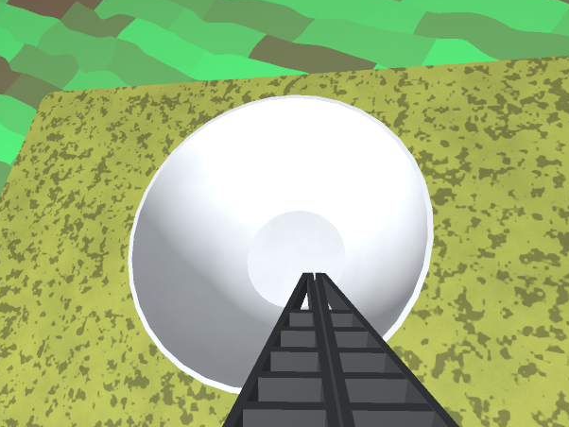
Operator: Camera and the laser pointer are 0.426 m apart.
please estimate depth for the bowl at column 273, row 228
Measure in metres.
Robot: The distance between the lens and the bowl at column 273, row 228 is 0.328 m.
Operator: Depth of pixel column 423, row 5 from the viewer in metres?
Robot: In camera coordinates, pixel column 423, row 5 has a depth of 0.38 m.
